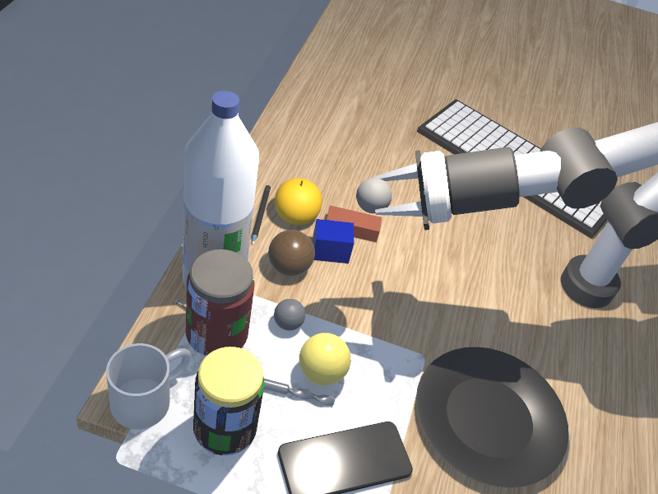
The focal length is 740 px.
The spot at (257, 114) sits 103.4 in from the camera.
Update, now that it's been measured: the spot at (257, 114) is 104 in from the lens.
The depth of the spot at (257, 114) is 104 in.
